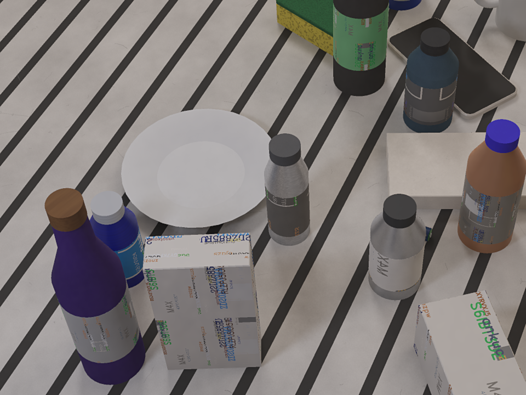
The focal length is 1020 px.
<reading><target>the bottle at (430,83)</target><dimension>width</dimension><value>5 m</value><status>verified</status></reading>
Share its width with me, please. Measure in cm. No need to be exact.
It looks closer to 5 cm, so I'd double-check that 5 m.
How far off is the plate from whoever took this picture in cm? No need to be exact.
Approximately 110 cm
